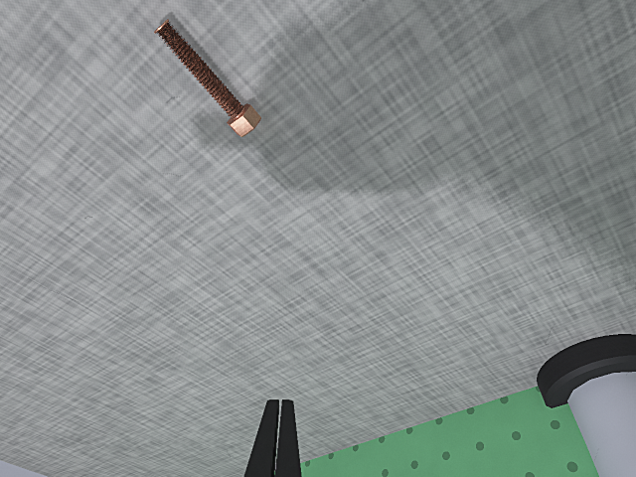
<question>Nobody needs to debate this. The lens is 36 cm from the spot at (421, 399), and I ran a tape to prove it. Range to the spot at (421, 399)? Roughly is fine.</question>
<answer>36 cm</answer>
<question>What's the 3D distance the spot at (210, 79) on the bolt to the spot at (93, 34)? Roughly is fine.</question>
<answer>approx. 5 cm</answer>
